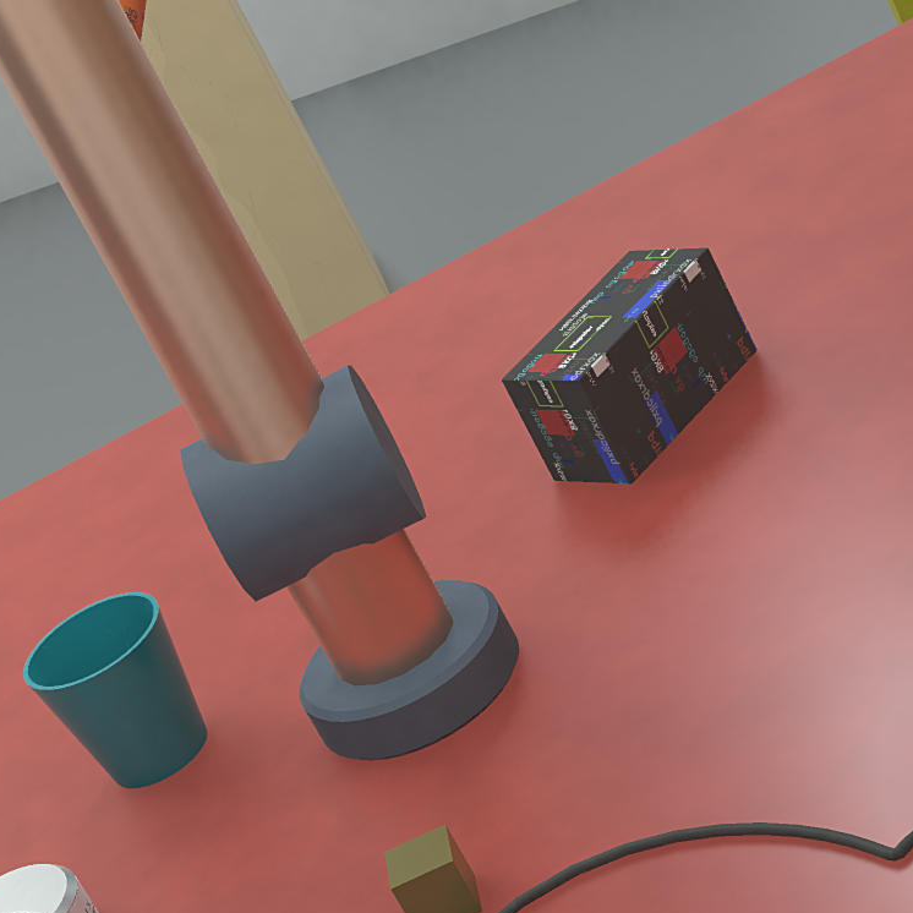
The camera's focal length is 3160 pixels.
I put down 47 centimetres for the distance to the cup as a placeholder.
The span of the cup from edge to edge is 8 centimetres.
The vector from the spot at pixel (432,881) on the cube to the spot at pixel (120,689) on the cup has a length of 30 centimetres.
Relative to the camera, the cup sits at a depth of 178 centimetres.
